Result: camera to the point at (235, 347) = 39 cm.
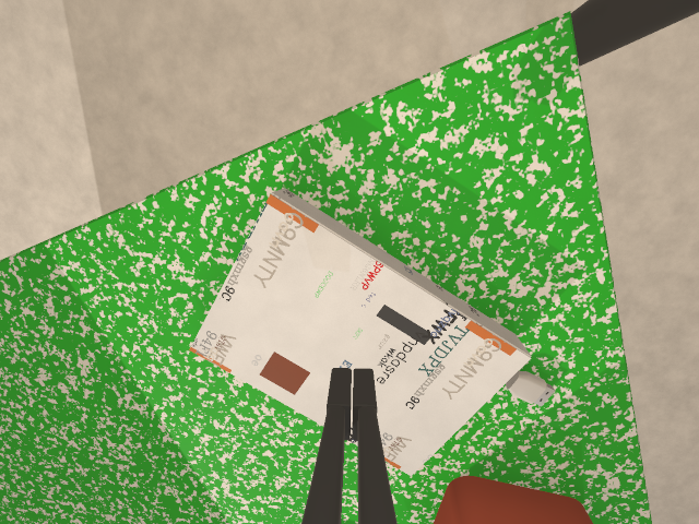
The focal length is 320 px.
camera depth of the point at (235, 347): 39 cm
